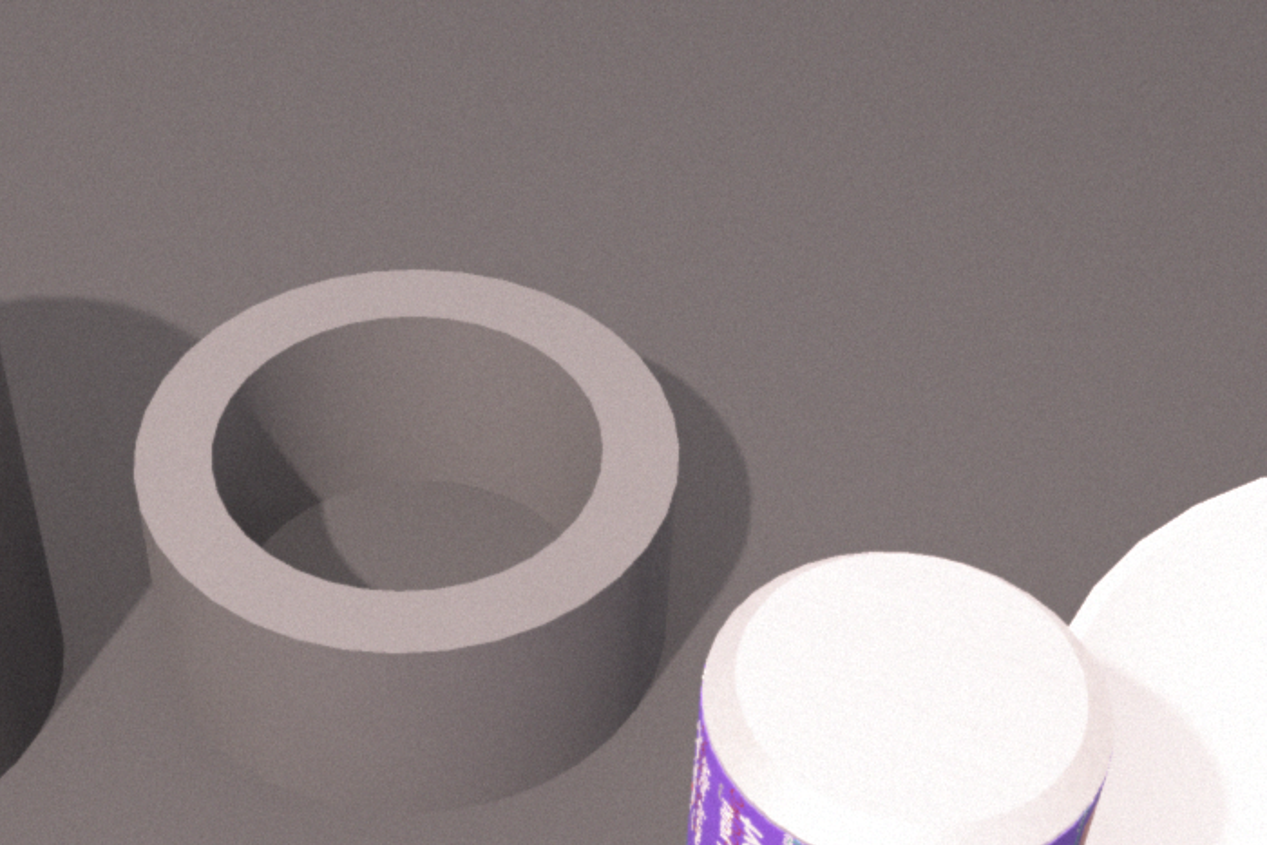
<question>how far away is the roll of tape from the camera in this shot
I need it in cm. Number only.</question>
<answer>40.8</answer>
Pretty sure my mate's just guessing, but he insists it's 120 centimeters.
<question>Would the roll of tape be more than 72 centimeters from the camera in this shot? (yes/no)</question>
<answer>No.</answer>
